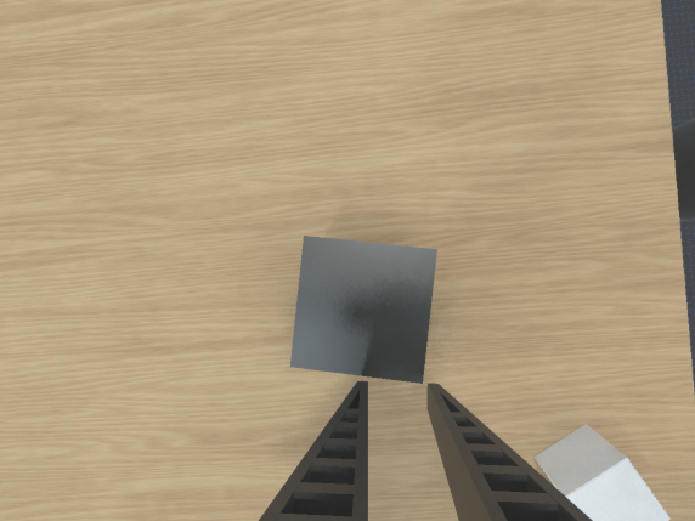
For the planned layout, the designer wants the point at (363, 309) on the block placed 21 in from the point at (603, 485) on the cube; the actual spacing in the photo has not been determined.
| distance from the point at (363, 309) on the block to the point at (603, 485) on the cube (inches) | 5.6 |
